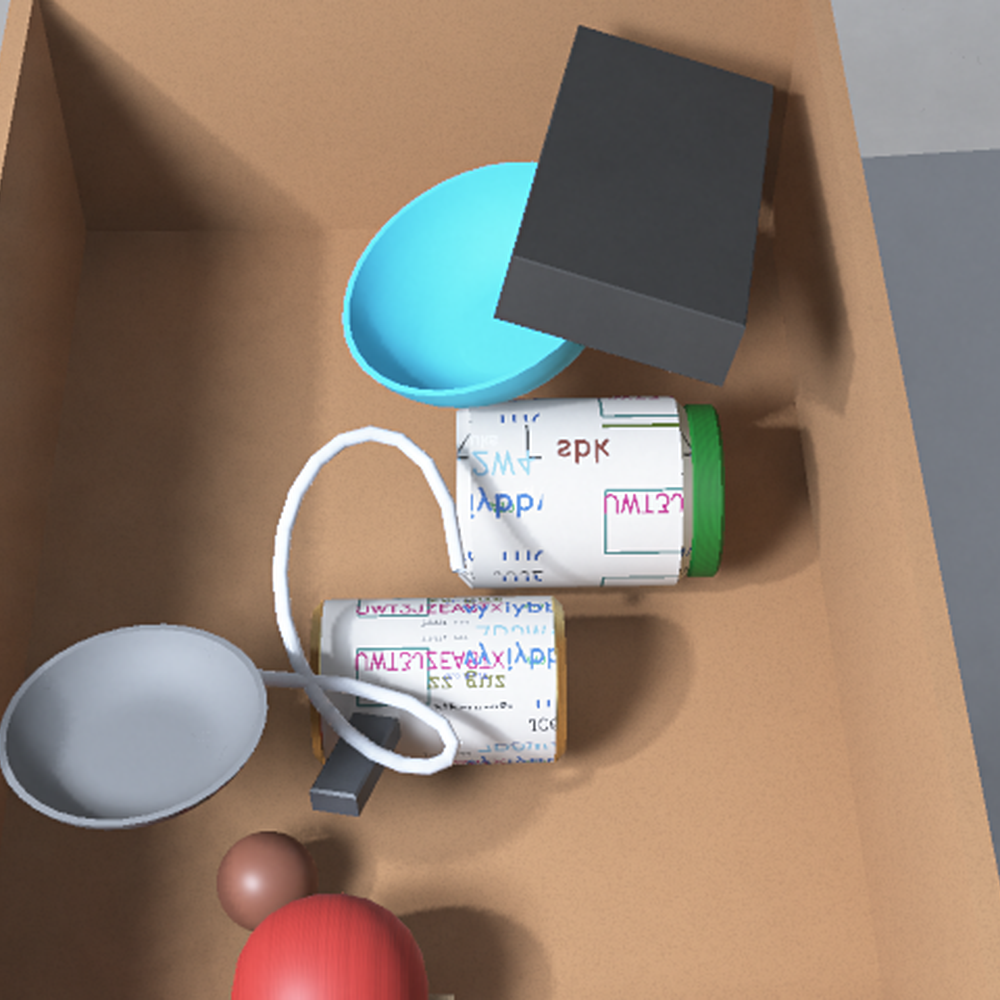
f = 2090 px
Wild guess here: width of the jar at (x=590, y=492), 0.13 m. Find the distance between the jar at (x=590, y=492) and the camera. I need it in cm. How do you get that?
Physical size ≈ 12.0 cm
Endpoints: (459, 494), (724, 489)
Apparent size = sqrt((724 - 459)^2 + (494 - 489)^2) = 265 px
Depth = focal length * physical size / apparent size = 2090 * 12.0 / 265 = 94.6 cm
